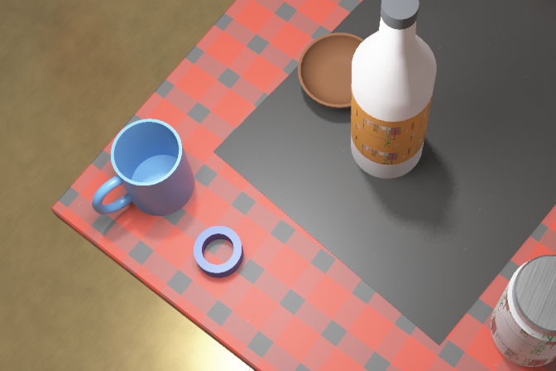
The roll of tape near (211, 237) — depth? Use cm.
104.3 cm
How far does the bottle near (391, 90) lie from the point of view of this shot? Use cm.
90.1 cm
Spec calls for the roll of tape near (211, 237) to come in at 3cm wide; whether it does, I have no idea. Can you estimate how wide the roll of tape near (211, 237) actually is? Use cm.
4.7 cm
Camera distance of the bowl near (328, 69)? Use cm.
113.2 cm
